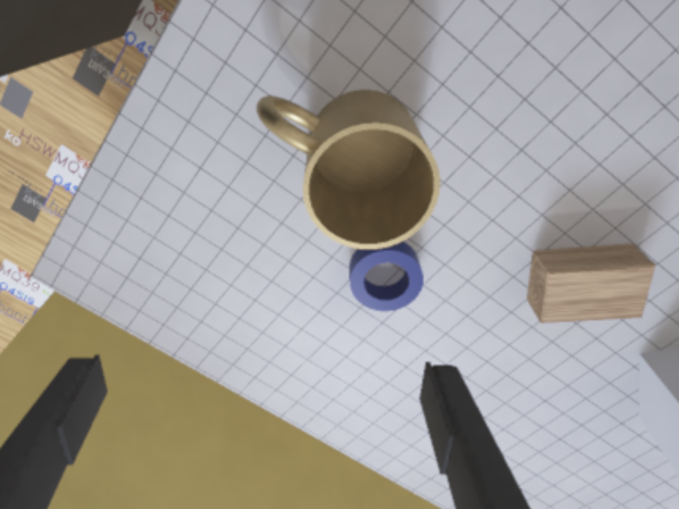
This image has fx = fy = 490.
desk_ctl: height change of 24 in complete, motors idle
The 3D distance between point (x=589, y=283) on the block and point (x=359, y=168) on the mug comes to 6.6 in.
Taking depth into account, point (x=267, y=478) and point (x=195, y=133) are 22.2 in apart.
